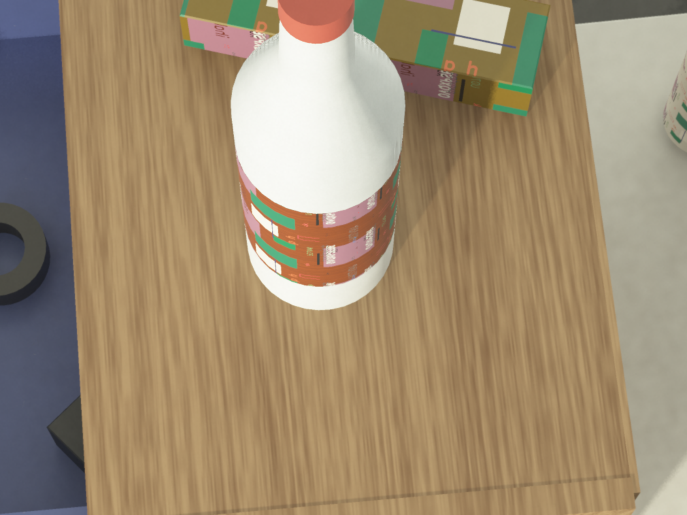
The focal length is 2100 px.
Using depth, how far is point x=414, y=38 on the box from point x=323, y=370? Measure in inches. 7 in or so.
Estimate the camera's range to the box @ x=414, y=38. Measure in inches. 42.7 in from the camera.
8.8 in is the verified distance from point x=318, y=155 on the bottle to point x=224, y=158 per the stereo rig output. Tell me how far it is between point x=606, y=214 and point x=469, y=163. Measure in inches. Straight line: 21 in.
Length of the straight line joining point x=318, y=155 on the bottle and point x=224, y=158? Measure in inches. The answer is 8.8 in.
